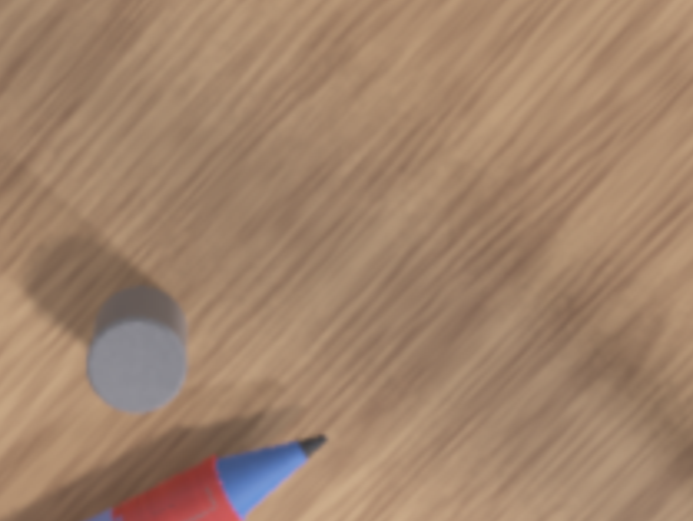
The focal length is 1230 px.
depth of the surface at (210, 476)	31cm
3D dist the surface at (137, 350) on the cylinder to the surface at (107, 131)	5cm
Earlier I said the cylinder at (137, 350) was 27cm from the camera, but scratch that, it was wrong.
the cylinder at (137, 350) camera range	28cm
